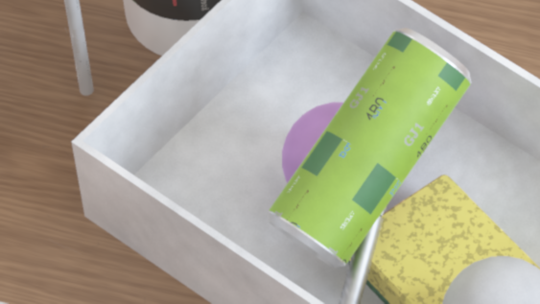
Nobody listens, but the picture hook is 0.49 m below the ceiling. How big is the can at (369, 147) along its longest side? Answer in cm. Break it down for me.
Depth ≈ 176.2 cm
Edge pixels: (301, 245), (439, 47)
Span in pixels = √((439 − 301)² + (245 − 47)²) = 241 px
Focal length ≈ 3160 px
Physical span = depth × span in pixels / focal length = 176.2 × 241 / 3160 = 13.4 cm
